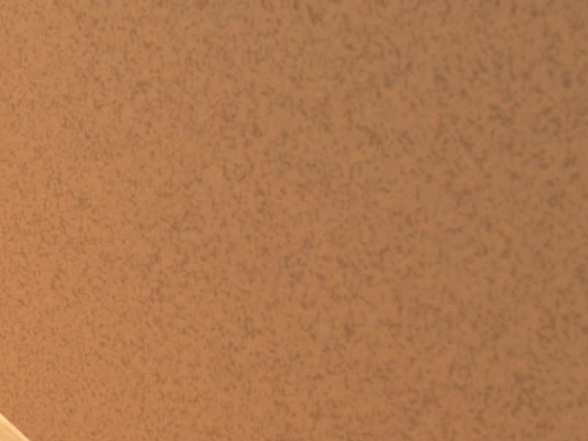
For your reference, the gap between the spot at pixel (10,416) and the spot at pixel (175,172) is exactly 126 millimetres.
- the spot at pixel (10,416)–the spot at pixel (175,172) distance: 126 millimetres
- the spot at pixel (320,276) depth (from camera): 400 millimetres
